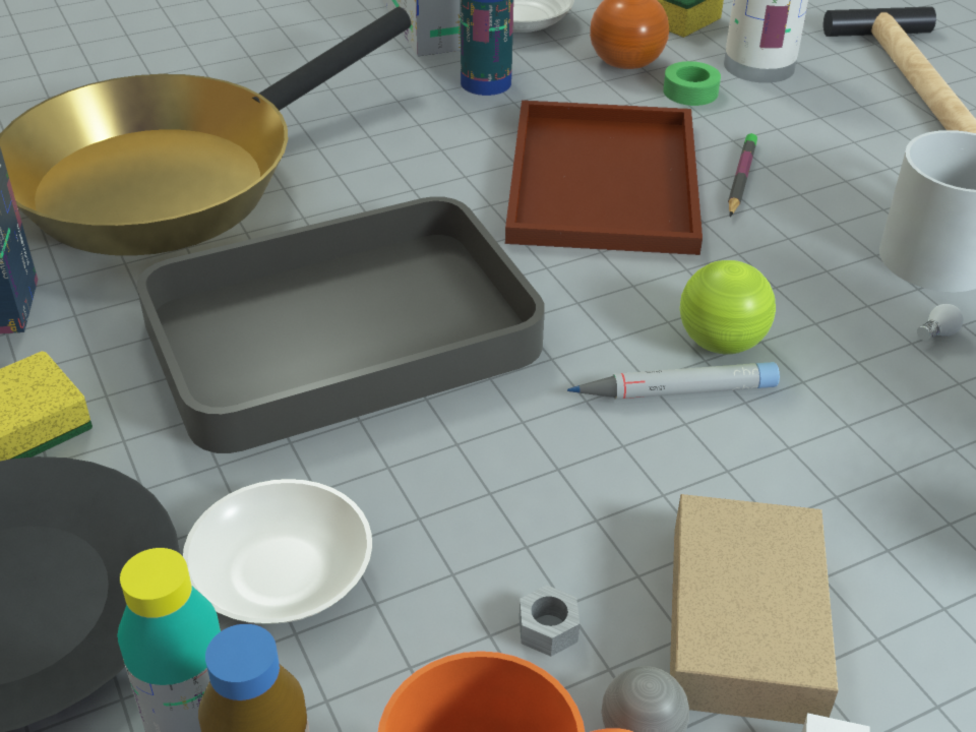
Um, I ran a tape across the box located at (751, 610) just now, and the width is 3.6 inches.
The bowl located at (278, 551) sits 30.7 inches from the camera.
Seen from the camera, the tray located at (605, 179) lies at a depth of 44 inches.
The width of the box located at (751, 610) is 3.6 inches.
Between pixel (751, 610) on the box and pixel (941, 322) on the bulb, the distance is 13.8 inches.
